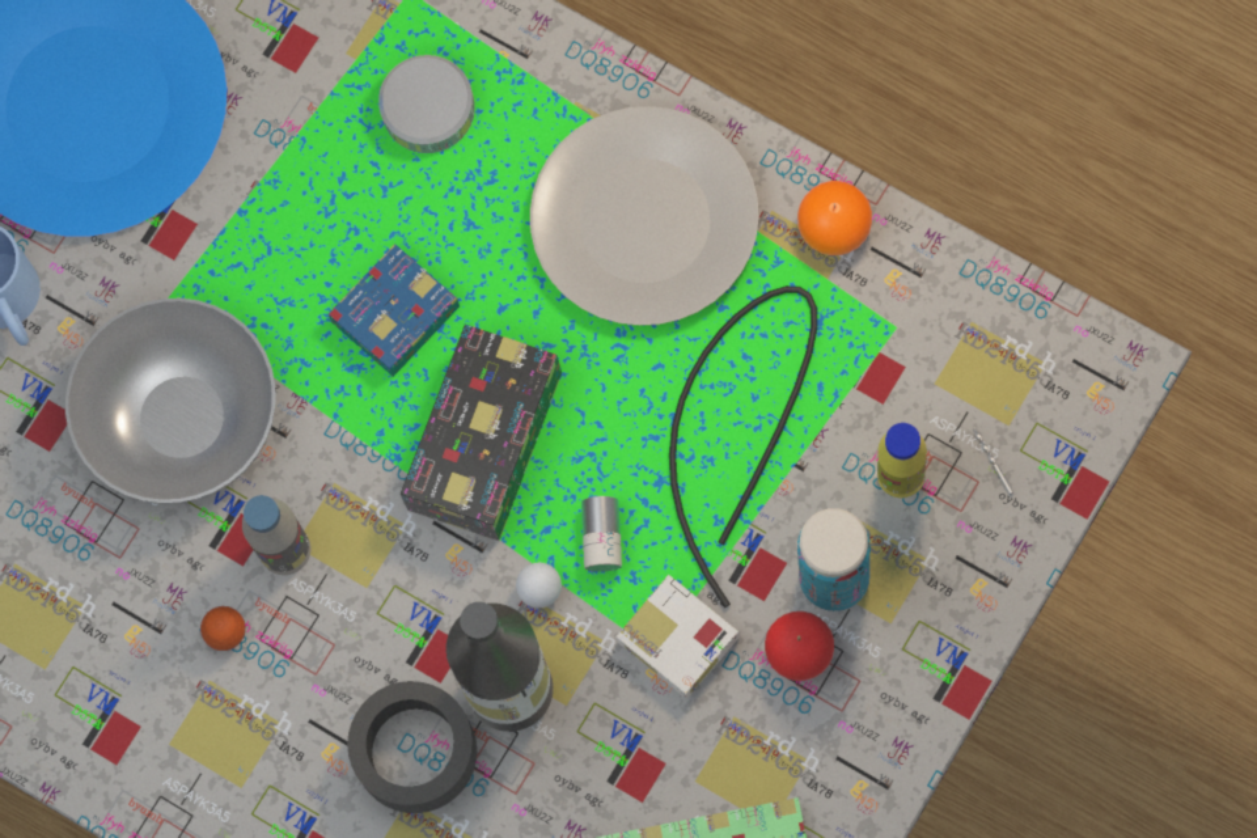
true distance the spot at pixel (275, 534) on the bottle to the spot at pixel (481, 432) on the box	0.21 metres.
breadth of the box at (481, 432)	0.09 metres.
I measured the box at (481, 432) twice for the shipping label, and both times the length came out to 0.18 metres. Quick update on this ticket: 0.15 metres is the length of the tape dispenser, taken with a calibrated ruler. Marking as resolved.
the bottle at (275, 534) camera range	3.51 metres.
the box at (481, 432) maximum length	0.18 metres.
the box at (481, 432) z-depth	3.58 metres.
